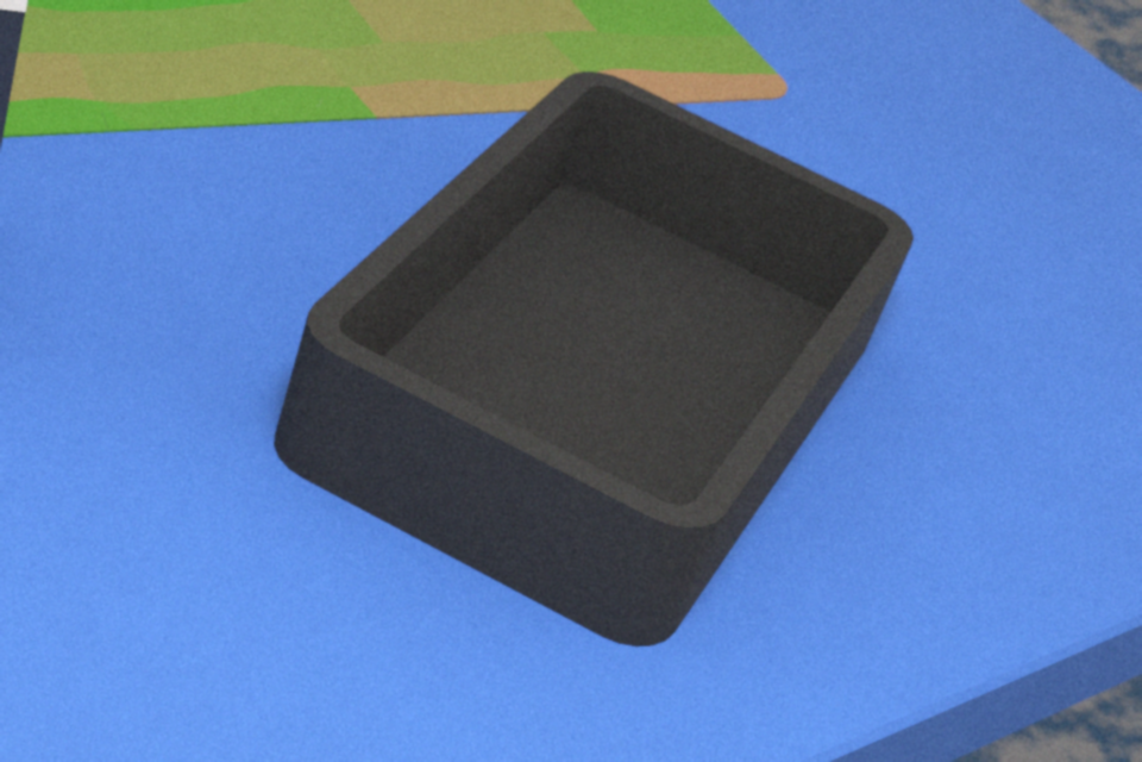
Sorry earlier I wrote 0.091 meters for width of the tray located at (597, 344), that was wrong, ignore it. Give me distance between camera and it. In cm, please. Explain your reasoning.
True size ≈ 12.0 cm
Edge pixels: (391, 234), (797, 449)
Apparent size = √((797 − 391)² + (449 − 234)²) = 459 px
Focal length ≈ 2500 px
Depth = focal length × true size ÷ apparent size = 2500 × 12.0 ÷ 459 = 65.4 cm
